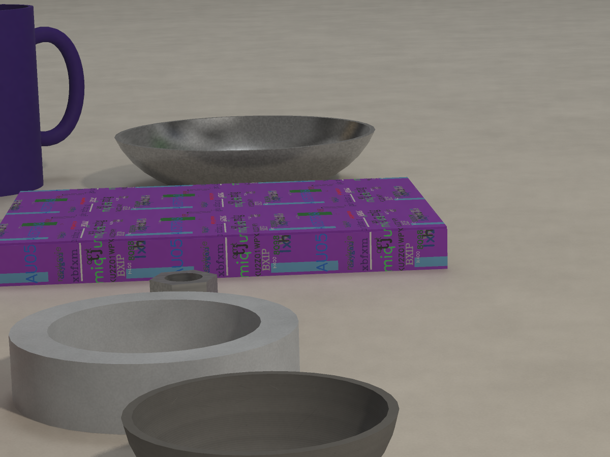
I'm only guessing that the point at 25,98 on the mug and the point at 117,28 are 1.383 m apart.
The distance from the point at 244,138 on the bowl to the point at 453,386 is 0.509 m.
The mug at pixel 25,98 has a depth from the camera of 1.005 m.
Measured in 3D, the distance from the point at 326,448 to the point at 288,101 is 1.03 m.
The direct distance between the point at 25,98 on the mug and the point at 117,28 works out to 1.426 m.
